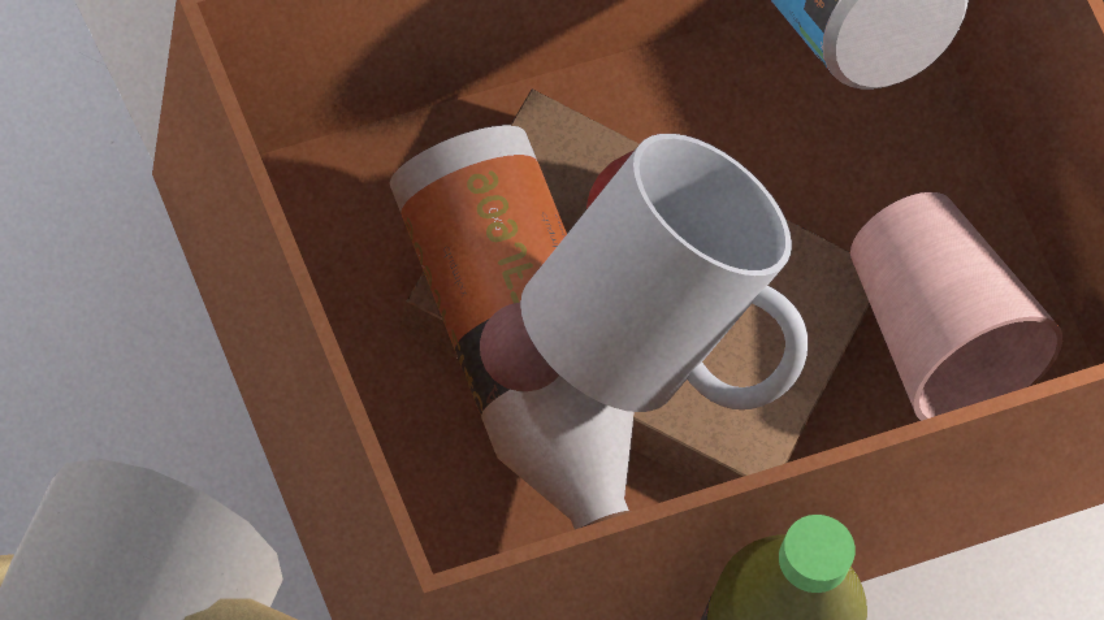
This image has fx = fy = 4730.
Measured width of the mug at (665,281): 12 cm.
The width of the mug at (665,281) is 12 cm.
